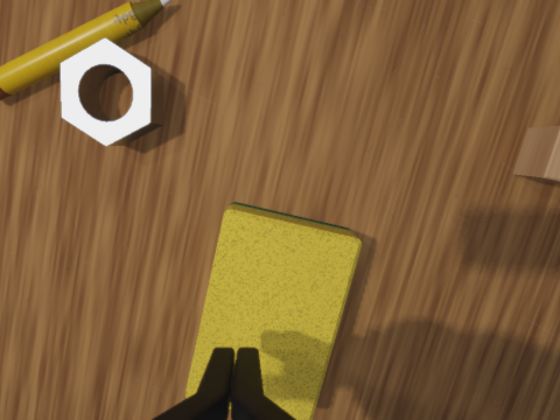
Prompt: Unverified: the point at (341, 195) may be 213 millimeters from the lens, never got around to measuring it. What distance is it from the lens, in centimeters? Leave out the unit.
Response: 18.8

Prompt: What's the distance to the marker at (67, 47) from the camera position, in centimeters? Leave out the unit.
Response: 16.3

